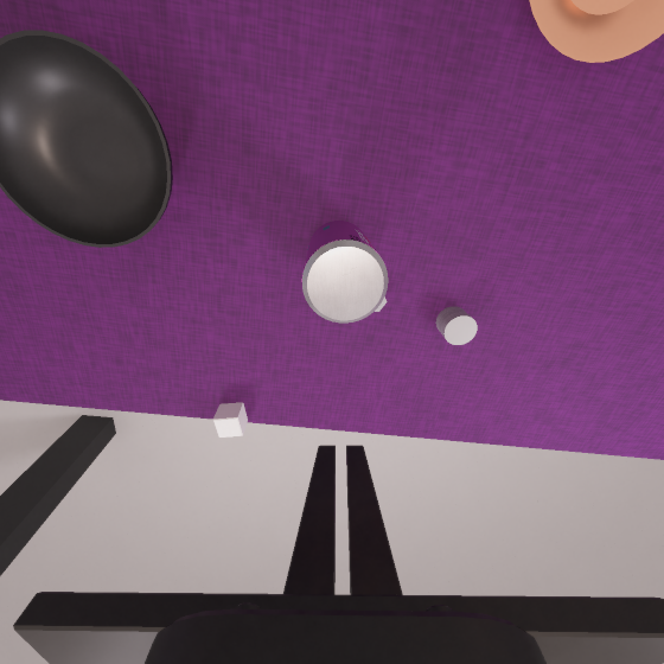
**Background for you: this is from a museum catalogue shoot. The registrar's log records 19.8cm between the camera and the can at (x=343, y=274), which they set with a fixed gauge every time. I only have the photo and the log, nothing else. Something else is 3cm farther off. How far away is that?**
22.8cm

